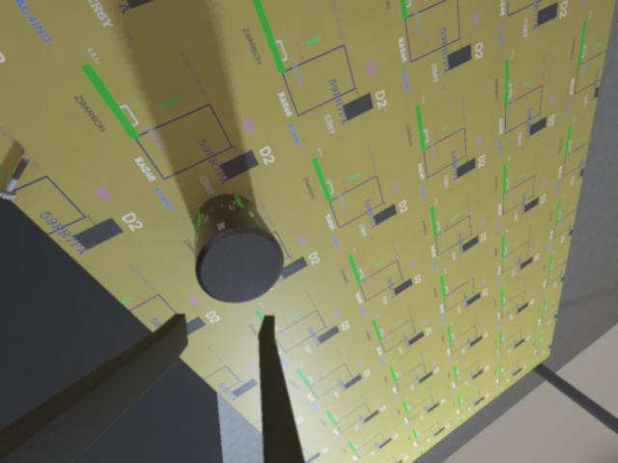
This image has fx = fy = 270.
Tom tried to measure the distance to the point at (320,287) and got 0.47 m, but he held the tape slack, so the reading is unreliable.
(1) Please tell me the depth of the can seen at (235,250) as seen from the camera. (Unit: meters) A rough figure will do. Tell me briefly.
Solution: Looks like 0.22 m.
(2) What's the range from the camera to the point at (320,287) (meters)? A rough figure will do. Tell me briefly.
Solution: It's 0.41 m away.
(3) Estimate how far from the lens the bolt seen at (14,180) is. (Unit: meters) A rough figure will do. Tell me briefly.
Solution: It's 0.23 m away.
